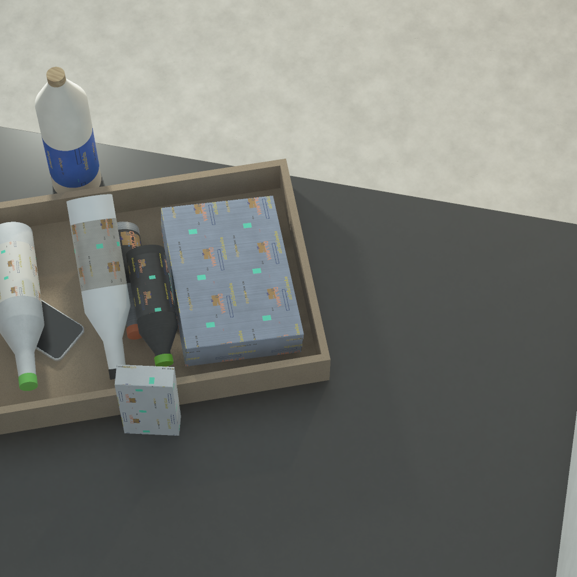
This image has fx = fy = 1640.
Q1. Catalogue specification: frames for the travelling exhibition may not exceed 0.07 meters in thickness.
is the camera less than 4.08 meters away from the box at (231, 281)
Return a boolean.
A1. true

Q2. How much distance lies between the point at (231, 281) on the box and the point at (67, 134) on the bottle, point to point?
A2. 0.37 meters

